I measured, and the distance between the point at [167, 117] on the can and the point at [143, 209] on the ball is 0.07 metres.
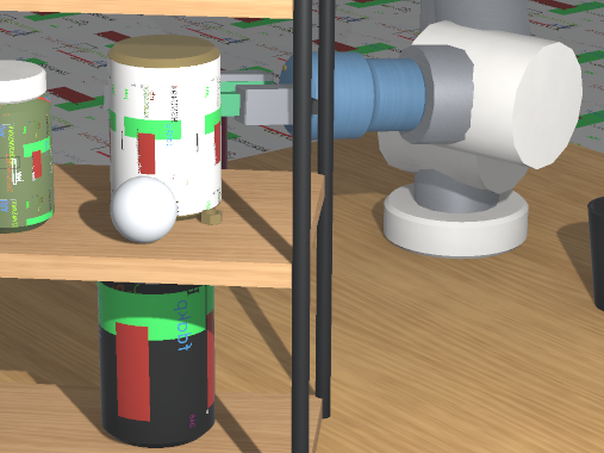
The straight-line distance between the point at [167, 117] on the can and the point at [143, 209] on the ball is 0.07 metres.
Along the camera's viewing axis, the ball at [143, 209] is 1.27 metres out.
